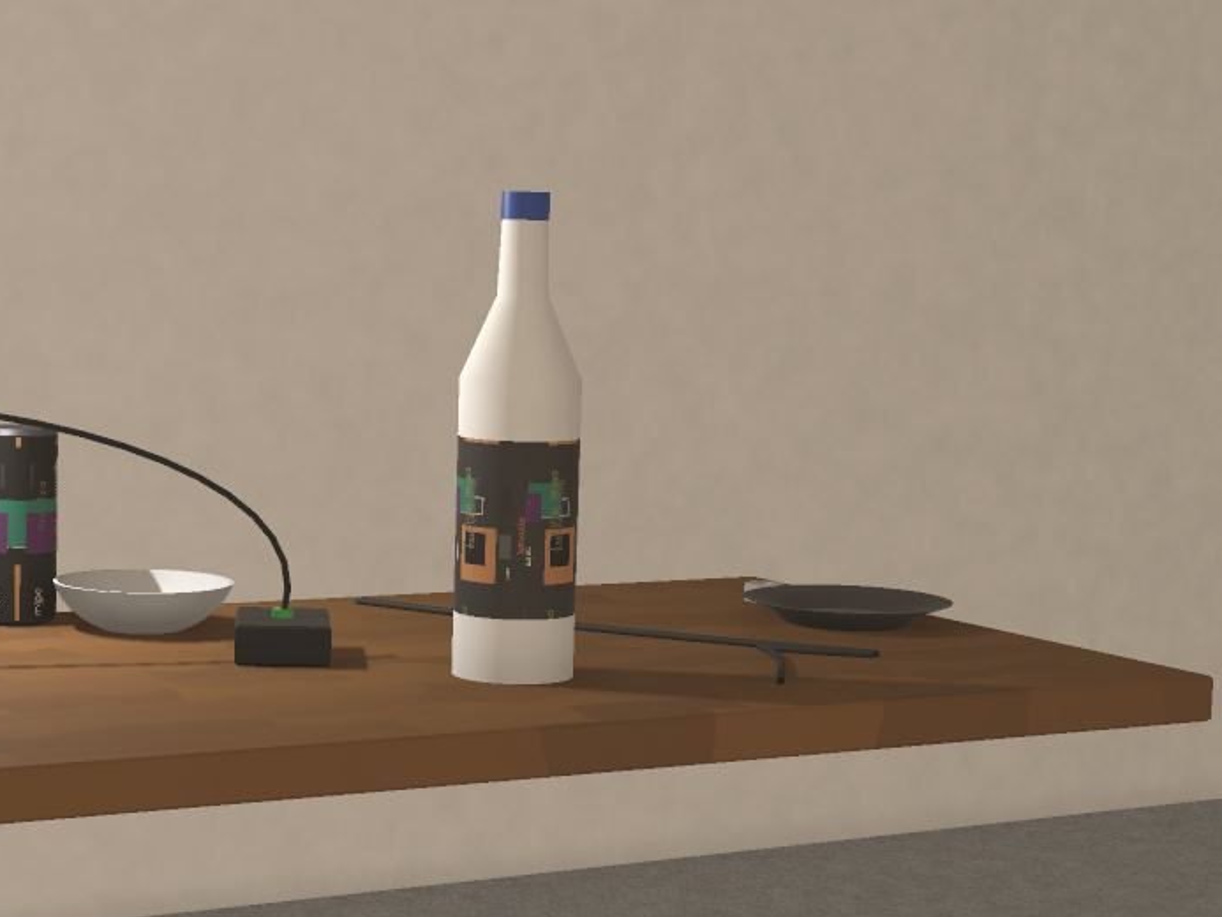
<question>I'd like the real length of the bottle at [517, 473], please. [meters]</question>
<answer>About 0.3 m</answer>
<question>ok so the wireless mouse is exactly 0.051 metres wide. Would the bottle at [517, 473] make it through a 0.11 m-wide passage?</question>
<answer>Yes</answer>
